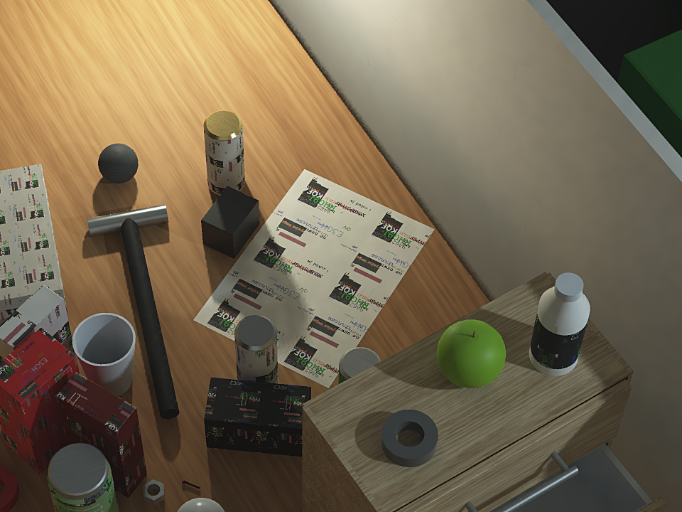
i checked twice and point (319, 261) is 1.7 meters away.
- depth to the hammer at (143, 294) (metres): 1.65
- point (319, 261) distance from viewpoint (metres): 1.7
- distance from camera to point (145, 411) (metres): 1.6
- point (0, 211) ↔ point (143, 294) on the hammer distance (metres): 0.17
